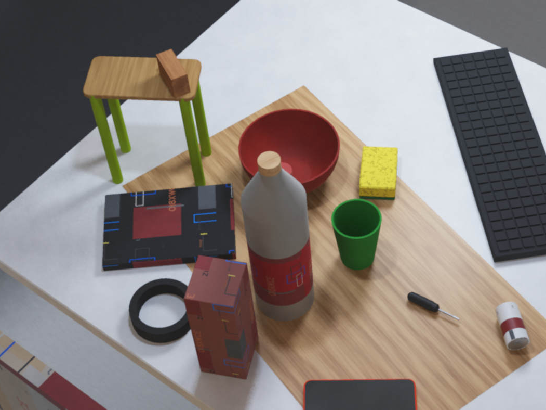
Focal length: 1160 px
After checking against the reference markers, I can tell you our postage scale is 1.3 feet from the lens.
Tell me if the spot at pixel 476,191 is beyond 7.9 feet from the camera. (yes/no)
No.
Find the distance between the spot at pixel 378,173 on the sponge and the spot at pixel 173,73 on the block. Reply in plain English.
Straight-line distance, the spot at pixel 378,173 on the sponge to the spot at pixel 173,73 on the block: 1.2 feet.
